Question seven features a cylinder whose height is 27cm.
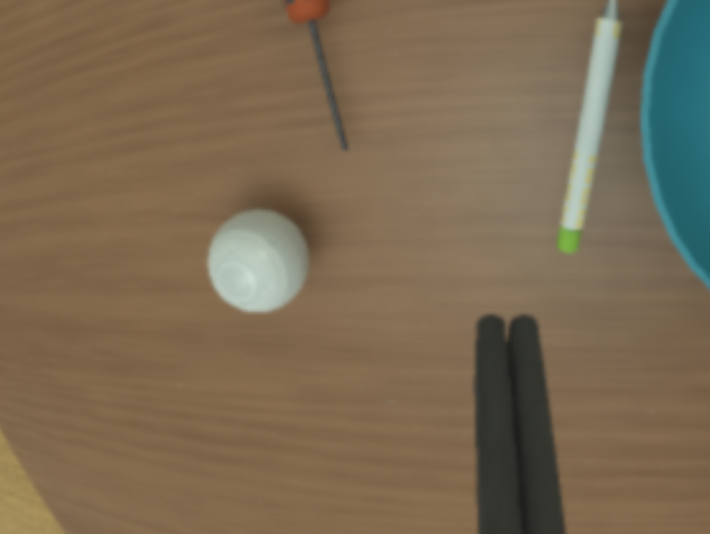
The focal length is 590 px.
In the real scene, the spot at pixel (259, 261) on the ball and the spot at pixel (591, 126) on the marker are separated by 18cm, point to point.
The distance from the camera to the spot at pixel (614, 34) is 23cm.
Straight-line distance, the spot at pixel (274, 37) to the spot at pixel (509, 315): 20cm.
